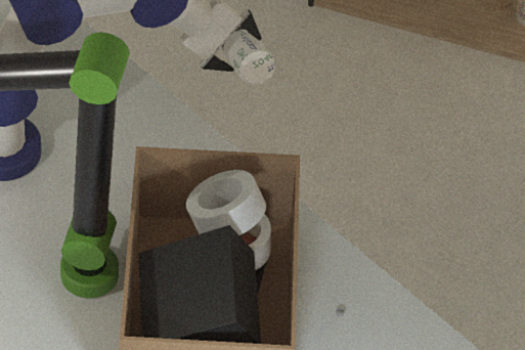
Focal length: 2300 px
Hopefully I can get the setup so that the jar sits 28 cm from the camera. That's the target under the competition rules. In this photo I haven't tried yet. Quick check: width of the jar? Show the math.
Depth ≈ 386.3 cm
Edges: (234, 68), (263, 45)
Apparent span = √((263 − 234)² + (68 − 45)²) = 37 px
True span = depth × apparent span ÷ focal length = 386.3 × 37 ÷ 2300 = 6.2 cm
